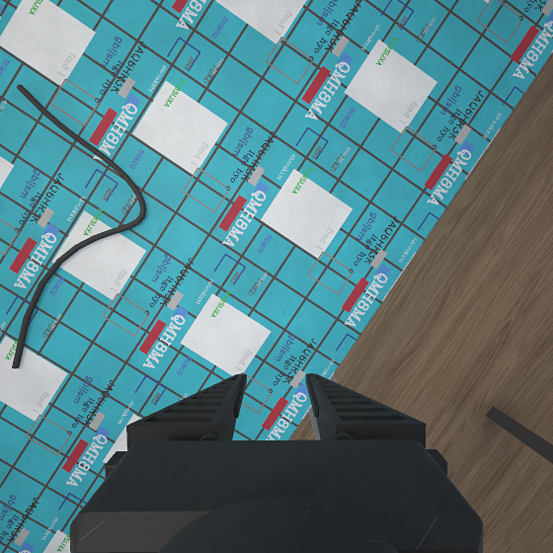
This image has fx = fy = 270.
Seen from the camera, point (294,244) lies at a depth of 30.2 centimetres.
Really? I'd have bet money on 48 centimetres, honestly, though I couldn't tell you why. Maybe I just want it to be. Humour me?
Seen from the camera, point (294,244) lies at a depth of 30.2 centimetres.
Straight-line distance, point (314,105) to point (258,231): 14.8 centimetres.
